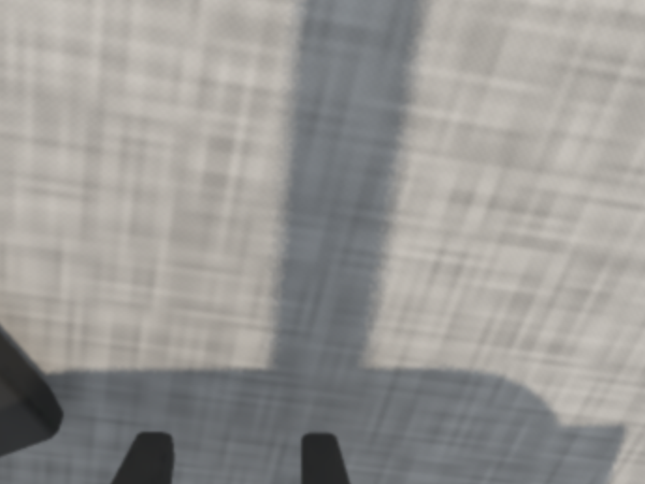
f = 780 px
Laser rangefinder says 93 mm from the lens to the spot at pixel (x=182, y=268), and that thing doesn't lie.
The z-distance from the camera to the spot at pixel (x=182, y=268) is 93 mm.
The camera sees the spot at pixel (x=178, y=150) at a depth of 83 mm.
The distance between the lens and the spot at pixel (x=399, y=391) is 107 mm.
